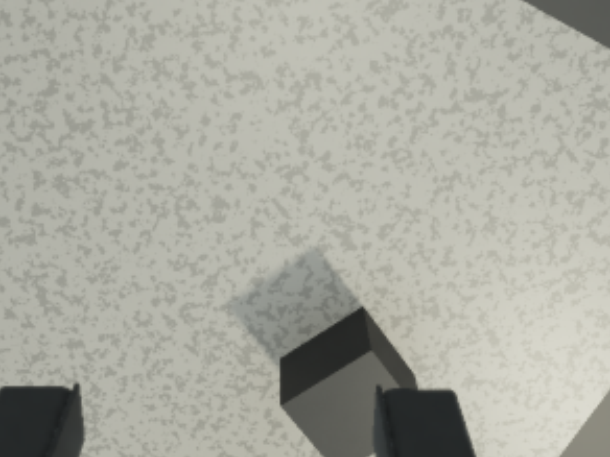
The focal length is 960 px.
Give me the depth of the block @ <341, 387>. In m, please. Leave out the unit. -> 0.259
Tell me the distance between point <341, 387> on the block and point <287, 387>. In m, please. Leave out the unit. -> 0.017
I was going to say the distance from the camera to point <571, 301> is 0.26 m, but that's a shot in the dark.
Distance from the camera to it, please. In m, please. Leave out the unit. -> 0.282
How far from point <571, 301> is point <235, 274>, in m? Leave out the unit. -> 0.099
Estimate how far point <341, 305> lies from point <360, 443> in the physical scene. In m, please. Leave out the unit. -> 0.041
